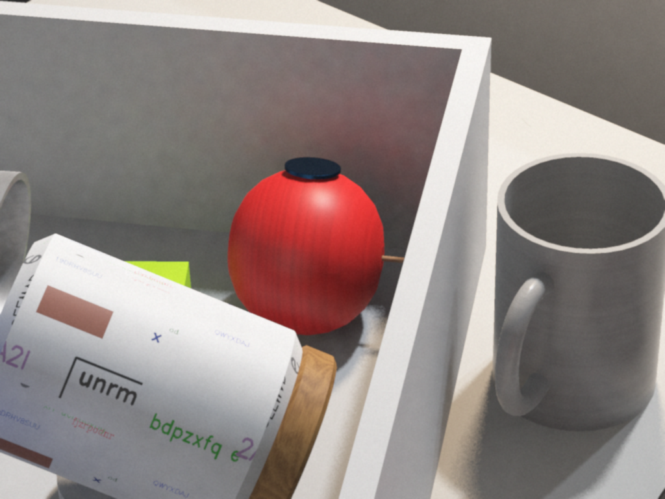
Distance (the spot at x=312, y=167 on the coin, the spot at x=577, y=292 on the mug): 145mm.
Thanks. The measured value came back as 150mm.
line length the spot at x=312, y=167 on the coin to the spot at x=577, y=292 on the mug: 150mm.
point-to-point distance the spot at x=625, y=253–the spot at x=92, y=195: 314mm.
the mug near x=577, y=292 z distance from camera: 840mm.
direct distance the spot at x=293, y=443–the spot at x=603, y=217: 221mm.
